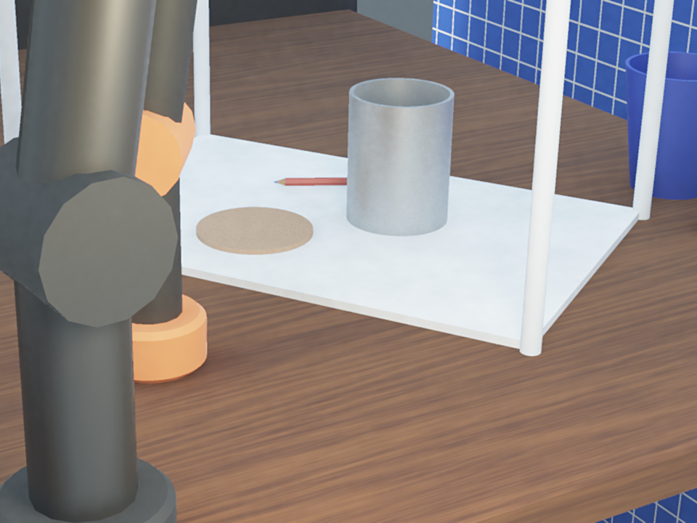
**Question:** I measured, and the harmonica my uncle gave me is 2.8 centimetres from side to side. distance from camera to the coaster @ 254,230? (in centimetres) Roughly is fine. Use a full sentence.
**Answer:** Along the camera's viewing axis, the coaster @ 254,230 is 112 centimetres out.

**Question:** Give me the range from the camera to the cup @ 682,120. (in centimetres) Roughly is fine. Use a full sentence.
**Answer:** The scene depth at the cup @ 682,120 is 120 centimetres.

